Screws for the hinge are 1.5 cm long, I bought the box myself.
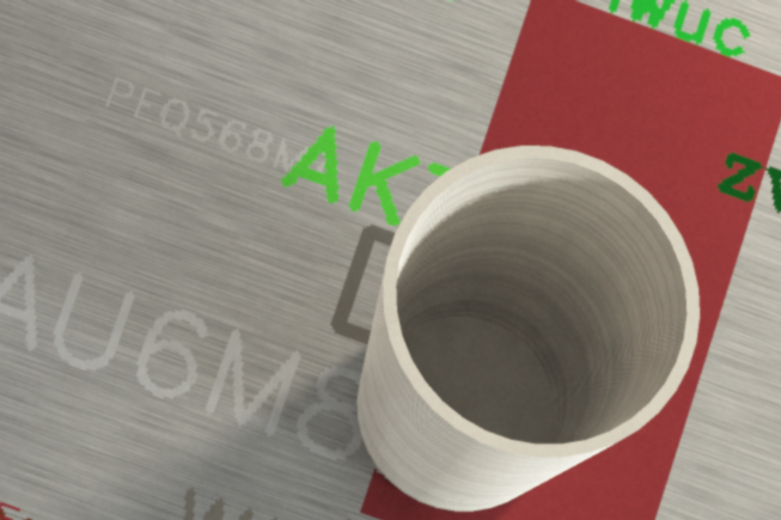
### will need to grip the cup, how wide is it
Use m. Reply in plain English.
The true width of the cup is 0.07 m.

